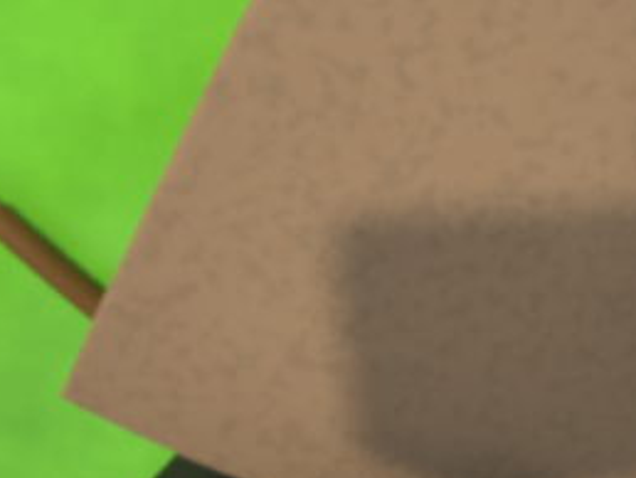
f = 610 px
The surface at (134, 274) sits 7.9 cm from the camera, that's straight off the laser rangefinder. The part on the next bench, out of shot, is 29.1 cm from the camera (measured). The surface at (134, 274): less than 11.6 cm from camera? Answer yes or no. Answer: yes
